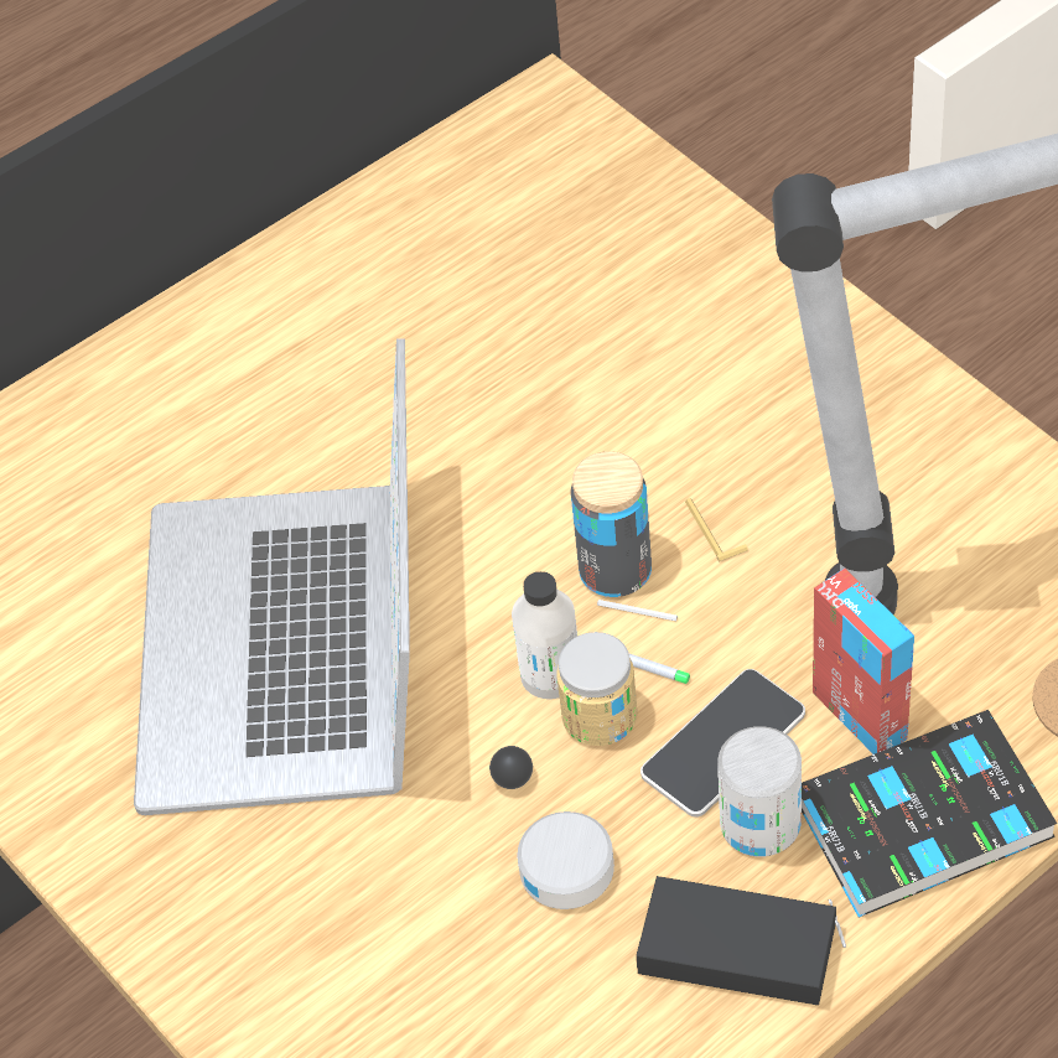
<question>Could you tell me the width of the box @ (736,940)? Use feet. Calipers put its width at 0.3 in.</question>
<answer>Roughly 0.3 ft. The 0.3 in figure must have the wrong number or unit.</answer>
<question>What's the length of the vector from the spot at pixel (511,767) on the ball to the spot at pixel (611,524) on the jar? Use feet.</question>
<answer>0.8 ft</answer>
